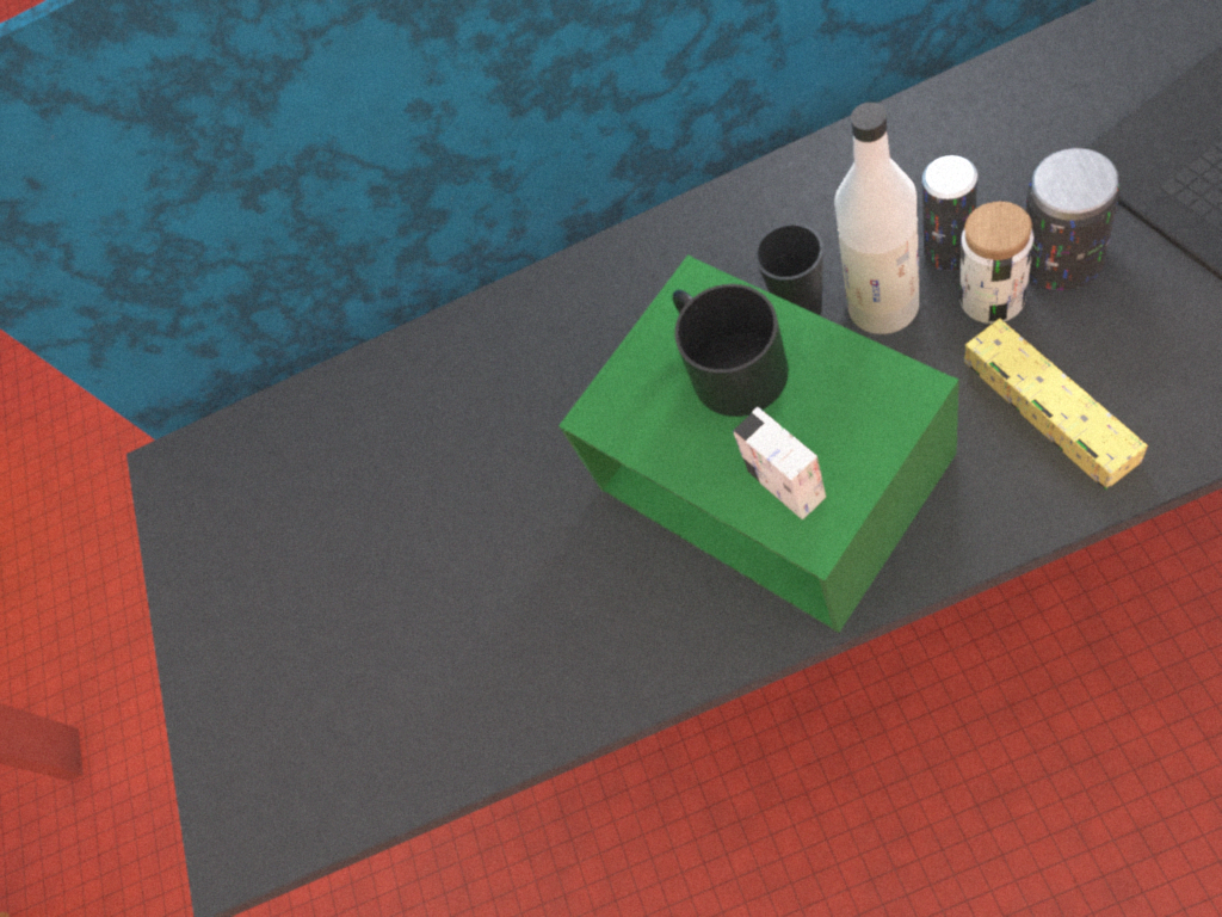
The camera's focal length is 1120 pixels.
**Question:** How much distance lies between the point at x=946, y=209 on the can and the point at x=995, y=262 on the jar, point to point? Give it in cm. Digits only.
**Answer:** 8.1

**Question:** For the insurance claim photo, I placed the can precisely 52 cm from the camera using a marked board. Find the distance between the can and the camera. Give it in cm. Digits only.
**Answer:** 52

